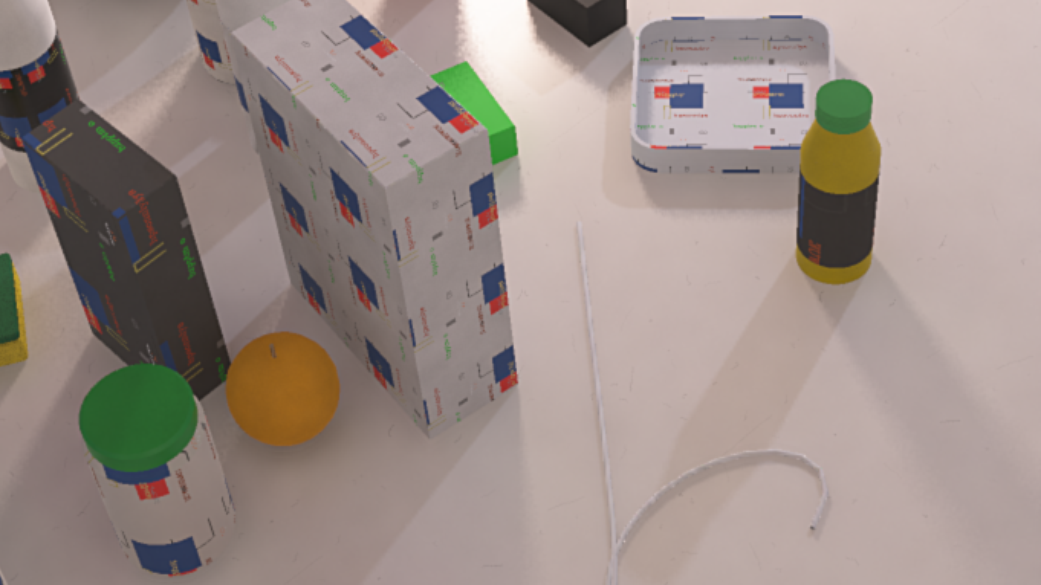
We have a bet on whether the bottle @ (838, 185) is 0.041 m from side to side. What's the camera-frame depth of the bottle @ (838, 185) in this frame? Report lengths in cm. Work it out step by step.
True span ≈ 4.2 cm
Opposite edges: (799, 178), (877, 185)
Apparent span = √((877 - 799)² + (185 - 178)²) = 78 px
Focal length ≈ 1980 px
Depth = focal length · true span / apparent span = 1980 · 4.2 / 78 = 106.6 cm
